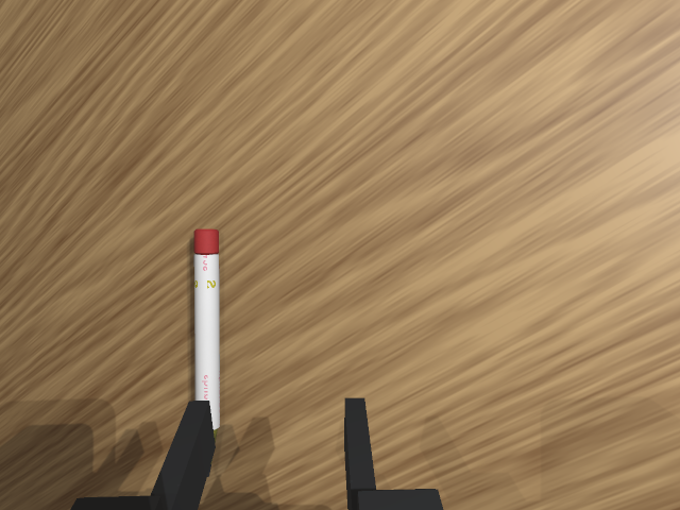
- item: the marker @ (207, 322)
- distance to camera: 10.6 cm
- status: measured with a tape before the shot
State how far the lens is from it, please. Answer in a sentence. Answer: The depth at the marker @ (207, 322) is 10.6 cm.
